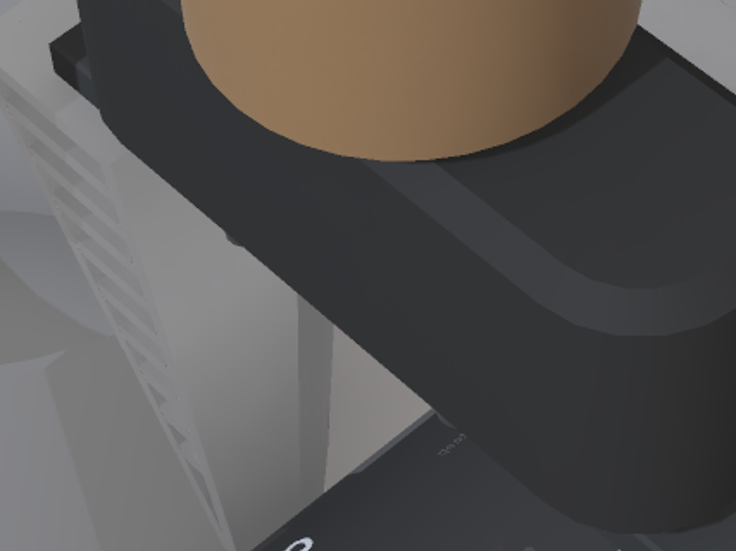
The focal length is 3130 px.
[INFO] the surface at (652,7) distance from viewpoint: 225.3cm
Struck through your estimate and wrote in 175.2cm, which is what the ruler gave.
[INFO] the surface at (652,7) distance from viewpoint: 175.2cm
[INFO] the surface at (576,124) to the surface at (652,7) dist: 153.3cm
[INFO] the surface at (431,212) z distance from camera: 23.1cm
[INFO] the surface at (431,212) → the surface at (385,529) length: 9.1cm
